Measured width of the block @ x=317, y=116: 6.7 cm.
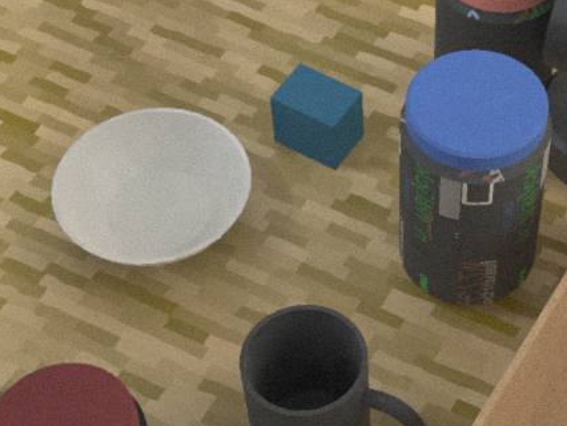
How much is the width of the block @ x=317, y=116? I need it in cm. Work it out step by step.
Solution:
True size = 6.7 cm (from the question)
So the width is 6.7 cm.
